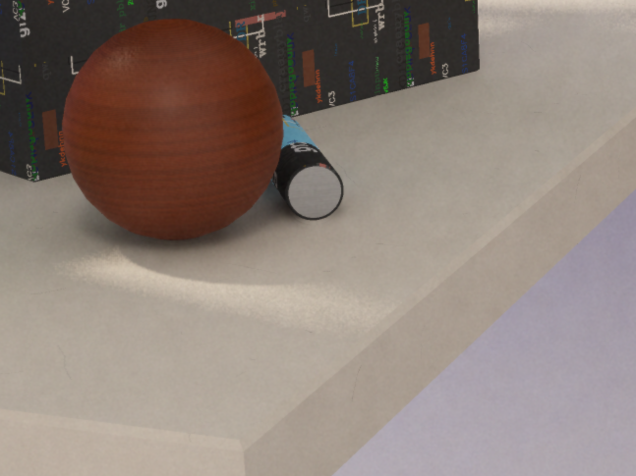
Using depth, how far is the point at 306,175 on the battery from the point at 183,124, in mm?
59
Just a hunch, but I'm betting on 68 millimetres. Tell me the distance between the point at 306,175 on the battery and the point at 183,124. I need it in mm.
59
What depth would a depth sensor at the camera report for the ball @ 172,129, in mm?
673
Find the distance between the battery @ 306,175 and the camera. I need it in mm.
719
